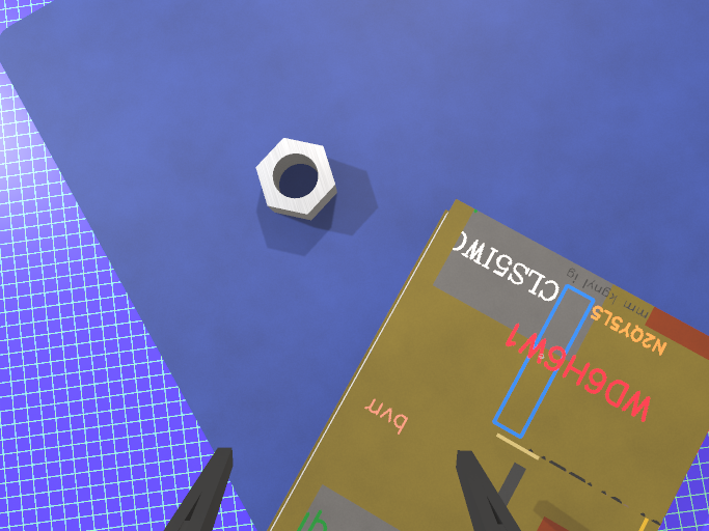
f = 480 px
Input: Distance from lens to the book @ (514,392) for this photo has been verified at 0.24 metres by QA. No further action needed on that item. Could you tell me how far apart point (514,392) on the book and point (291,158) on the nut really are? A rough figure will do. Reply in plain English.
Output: 0.17 metres
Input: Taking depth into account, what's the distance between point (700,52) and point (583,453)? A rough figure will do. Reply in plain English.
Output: I get 0.24 metres.
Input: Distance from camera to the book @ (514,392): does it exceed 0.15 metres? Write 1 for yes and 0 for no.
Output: 1
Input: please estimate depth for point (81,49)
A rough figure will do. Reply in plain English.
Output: The depth is 0.29 metres.
